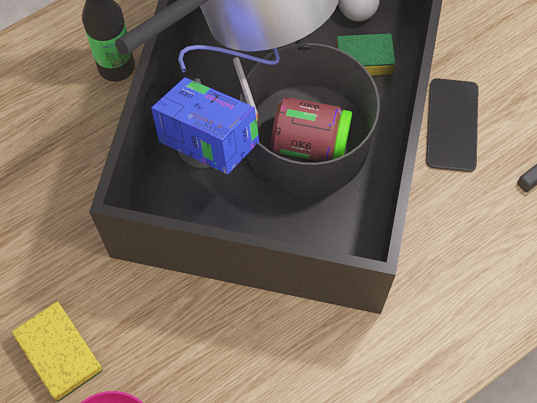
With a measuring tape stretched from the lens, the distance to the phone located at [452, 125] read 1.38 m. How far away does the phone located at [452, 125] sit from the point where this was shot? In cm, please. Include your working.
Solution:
Distance = 138.0 cm, as given
So the depth is 138.0 cm.
